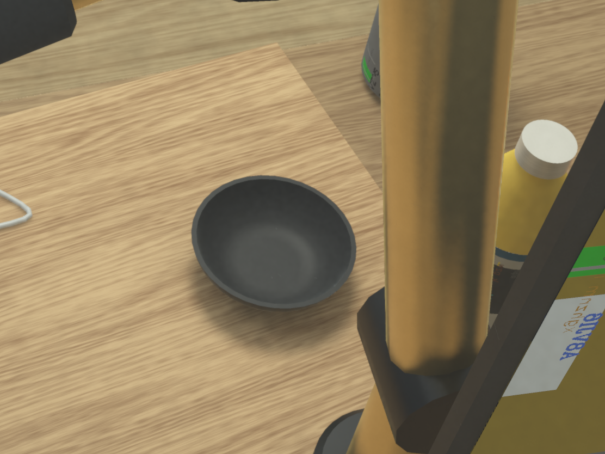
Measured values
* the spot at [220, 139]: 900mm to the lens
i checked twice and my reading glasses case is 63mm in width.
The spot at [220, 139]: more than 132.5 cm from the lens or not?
no
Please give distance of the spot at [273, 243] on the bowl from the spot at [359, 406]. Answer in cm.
11.8 cm
